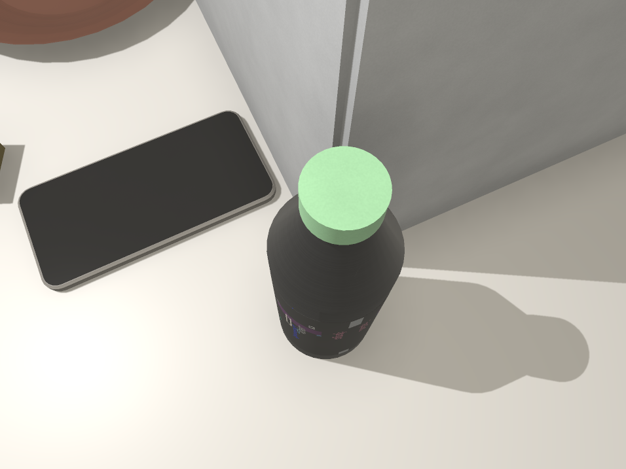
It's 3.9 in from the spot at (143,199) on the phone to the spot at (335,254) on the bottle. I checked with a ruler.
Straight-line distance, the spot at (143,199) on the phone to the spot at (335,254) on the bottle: 3.9 in.
